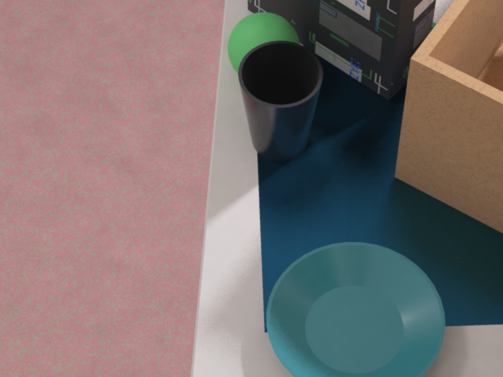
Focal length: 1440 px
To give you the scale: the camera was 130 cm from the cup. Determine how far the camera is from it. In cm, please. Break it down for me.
Depth = 130.0 cm (from the question)
So the depth is 130.0 cm.
